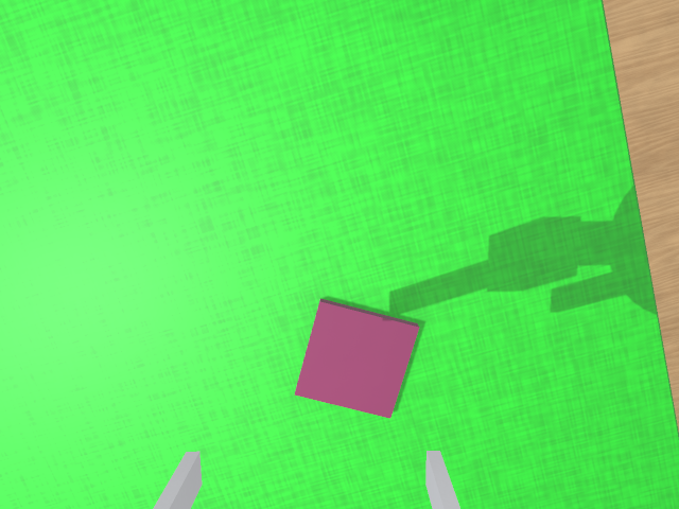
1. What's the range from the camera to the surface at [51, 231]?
22 cm
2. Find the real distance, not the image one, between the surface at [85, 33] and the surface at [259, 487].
24.4 cm
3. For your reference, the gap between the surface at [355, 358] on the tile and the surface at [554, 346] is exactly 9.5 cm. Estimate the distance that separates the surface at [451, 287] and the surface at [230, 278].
10.2 cm
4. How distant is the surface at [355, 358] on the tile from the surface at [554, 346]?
9.5 cm
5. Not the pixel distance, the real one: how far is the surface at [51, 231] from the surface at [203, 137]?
8.2 cm
